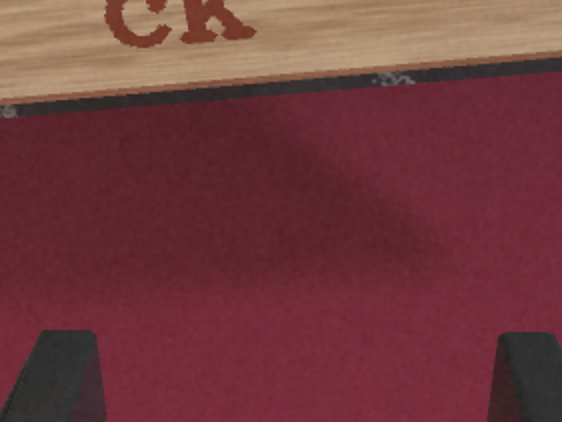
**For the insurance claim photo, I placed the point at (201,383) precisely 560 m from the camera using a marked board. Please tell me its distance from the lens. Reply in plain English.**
Roughly 557 millimetres. The 560 m figure must have the wrong number or unit.

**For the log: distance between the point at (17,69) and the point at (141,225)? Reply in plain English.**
Close to 589 millimetres.

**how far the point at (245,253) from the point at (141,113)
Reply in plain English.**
About 284 millimetres.

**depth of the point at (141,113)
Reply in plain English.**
It's roughly 896 millimetres from the lens.

